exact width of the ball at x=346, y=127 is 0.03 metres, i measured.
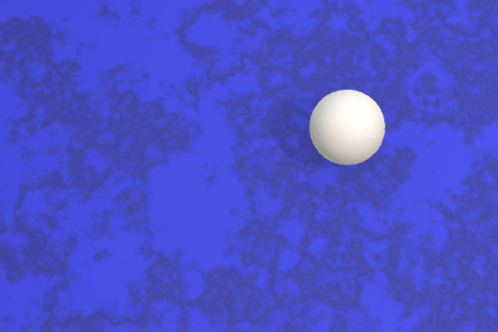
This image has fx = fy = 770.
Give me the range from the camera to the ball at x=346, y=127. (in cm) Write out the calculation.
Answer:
Real span = 3.0 cm, as given
Endpoints: (309, 127), (384, 127)
Span in the image = 384 − 309 = 75 px
Depth = focal length × real span / span in the image = 770 × 3.0 / 75 = 30.8 cm
